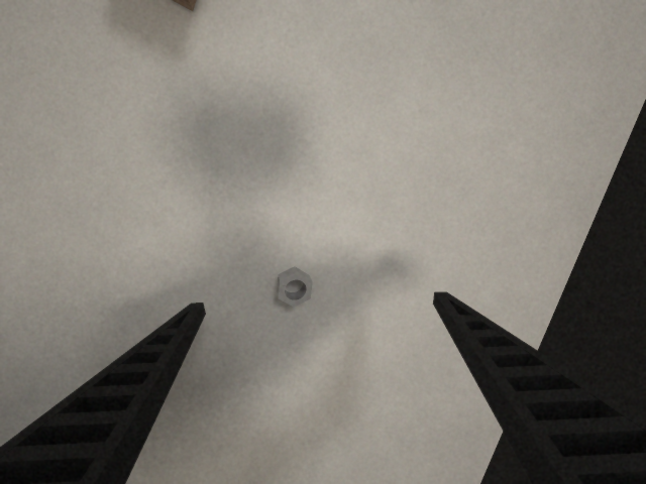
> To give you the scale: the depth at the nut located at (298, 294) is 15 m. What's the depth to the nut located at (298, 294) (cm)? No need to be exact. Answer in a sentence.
Roughly 15 centimeters. The 15 m figure must have the wrong number or unit.
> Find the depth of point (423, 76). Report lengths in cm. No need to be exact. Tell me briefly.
Depth: 14 centimeters.
